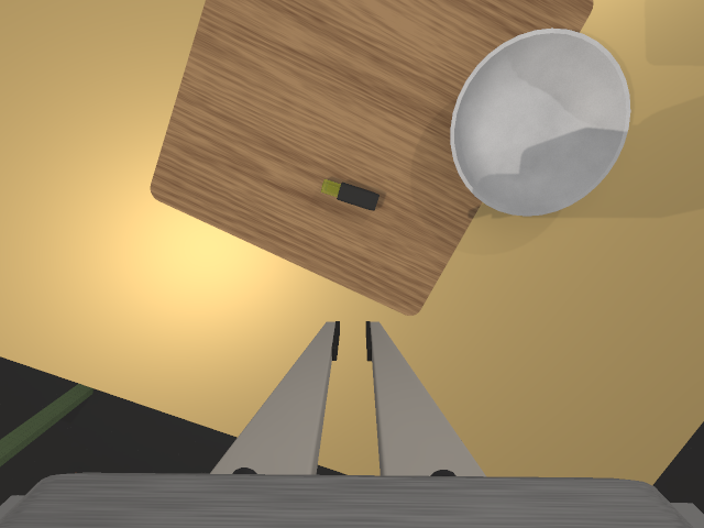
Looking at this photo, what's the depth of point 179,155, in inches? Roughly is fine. Depth: 11 in.
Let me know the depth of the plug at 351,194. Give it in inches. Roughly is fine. The camera is 11 in from the plug at 351,194.
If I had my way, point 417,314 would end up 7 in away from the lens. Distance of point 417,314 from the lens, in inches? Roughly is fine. Maybe 13 in.
